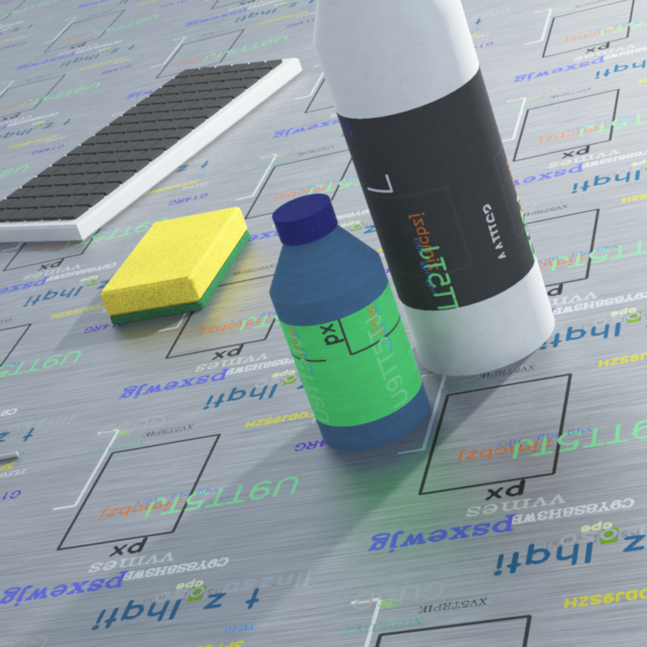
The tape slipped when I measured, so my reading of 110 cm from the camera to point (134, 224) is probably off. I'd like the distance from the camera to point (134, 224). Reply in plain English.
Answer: Somewhere near 128 cm.
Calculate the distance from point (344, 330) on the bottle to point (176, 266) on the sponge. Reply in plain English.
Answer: About 29 cm.
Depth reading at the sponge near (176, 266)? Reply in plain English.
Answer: It's roughly 111 cm from the lens.
